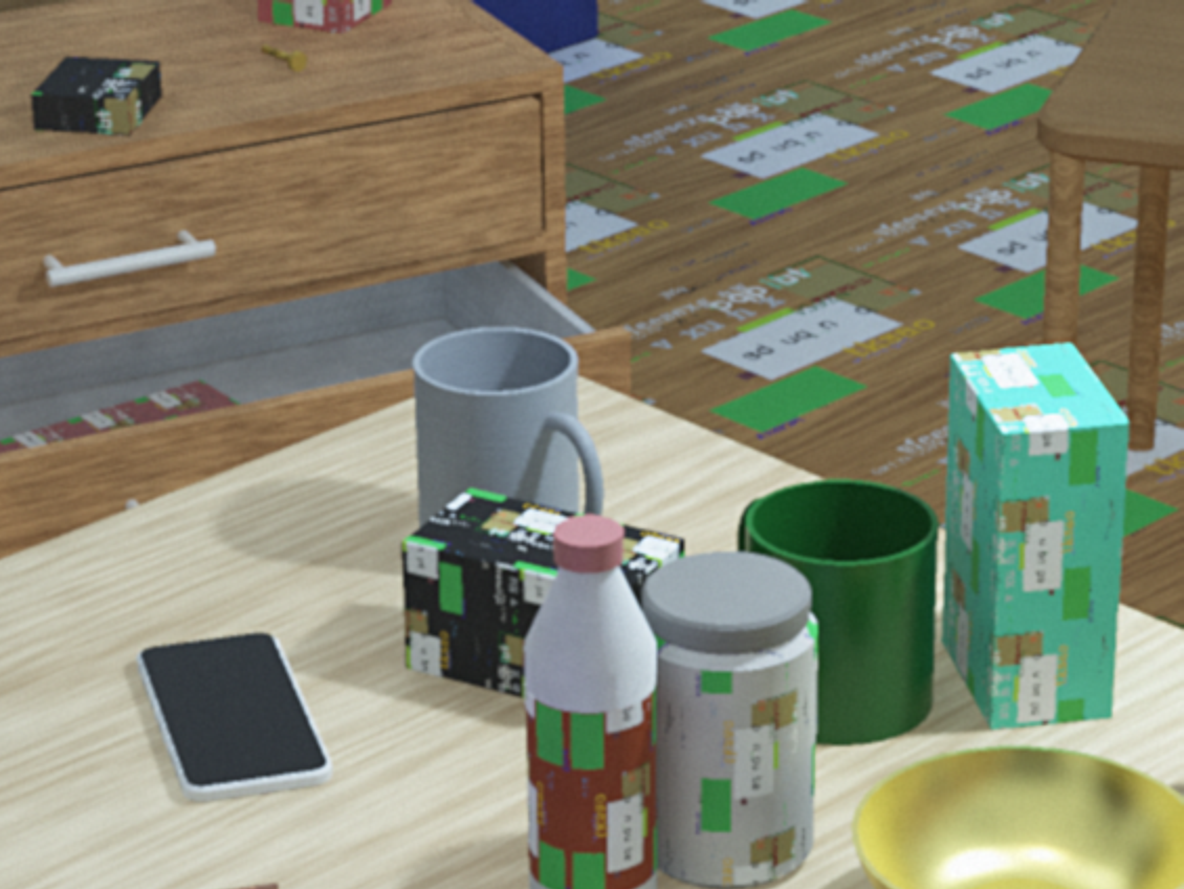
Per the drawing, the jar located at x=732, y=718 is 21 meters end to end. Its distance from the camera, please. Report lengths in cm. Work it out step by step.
21 meters can't be right, so I'll go by the picture.
Real size ≈ 15.0 cm
Edge pixels: (725, 551), (744, 888)
Size in the image = √((744 - 725)² + (888 - 551)²) = 338 px
Focal length ≈ 3850 px
Distance from the camera = focal length × real size / size in the image = 3850 × 15.0 / 338 = 170.9 cm
